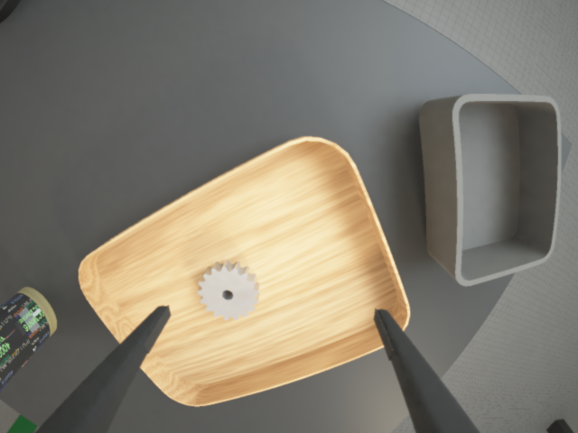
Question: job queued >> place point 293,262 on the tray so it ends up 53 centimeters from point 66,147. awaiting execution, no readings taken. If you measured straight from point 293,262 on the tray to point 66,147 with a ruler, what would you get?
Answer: 22 centimeters

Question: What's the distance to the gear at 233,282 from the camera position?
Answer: 22.6 centimeters

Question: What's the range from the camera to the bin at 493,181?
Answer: 21.7 centimeters

